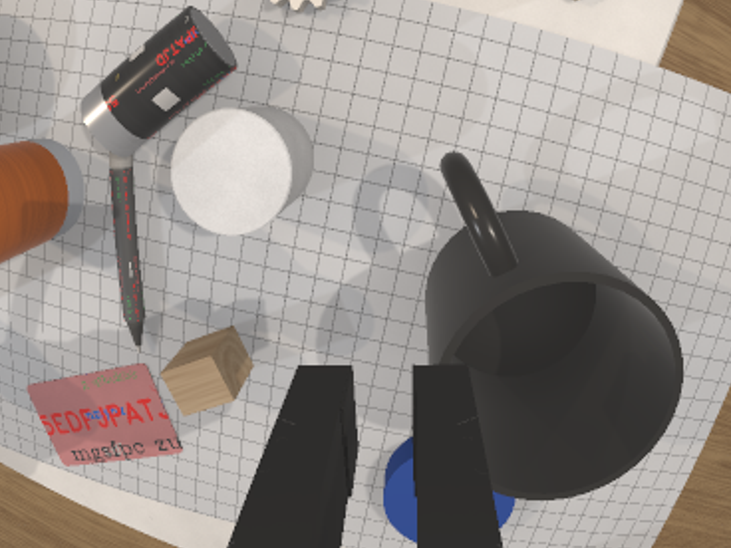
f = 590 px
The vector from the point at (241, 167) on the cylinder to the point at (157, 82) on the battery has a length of 2.1 inches.
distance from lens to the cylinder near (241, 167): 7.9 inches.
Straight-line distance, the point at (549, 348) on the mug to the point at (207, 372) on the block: 6 inches.
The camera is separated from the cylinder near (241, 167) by 7.9 inches.
